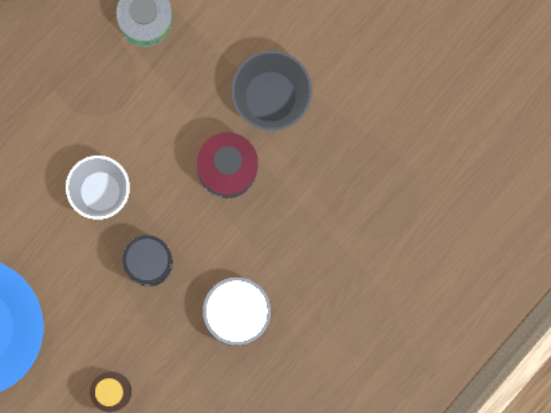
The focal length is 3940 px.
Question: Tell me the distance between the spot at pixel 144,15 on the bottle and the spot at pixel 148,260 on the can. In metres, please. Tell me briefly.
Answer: They're about 0.27 m apart.

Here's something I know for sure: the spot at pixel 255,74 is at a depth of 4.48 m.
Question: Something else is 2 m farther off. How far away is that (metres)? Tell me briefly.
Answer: Going by the figure you gave, it's 6.48 m.

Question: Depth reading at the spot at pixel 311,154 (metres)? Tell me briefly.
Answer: 4.49 m from the camera.

